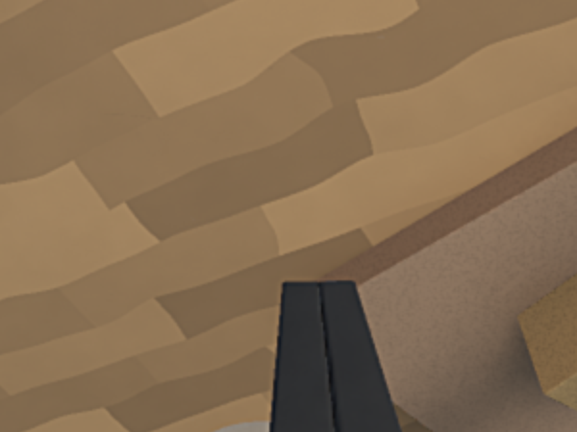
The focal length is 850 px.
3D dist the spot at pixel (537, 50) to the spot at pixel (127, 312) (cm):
25.8
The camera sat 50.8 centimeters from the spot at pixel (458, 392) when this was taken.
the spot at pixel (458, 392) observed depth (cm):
50.8
